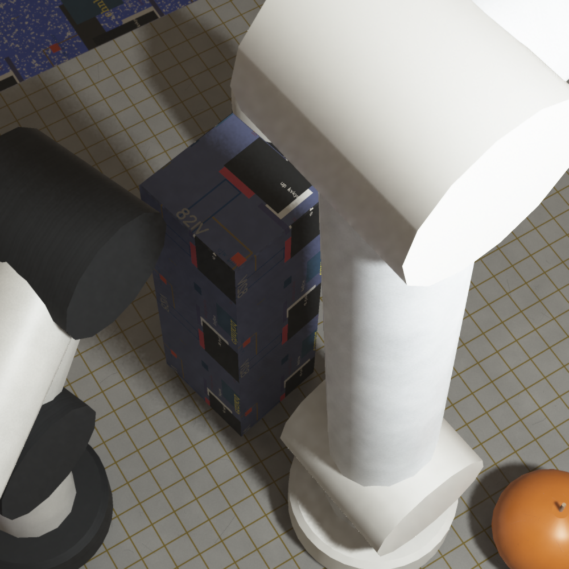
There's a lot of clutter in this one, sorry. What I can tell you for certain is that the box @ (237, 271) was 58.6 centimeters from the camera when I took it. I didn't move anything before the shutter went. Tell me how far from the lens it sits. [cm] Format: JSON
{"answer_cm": 58.6}
